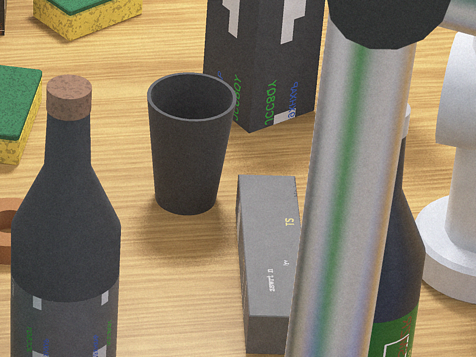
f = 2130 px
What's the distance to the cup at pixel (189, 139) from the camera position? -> 6 ft
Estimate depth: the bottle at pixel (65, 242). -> 5 ft
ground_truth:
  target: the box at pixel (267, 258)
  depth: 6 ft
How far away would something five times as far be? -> 30 ft
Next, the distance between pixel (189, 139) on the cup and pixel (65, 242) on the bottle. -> 1 ft
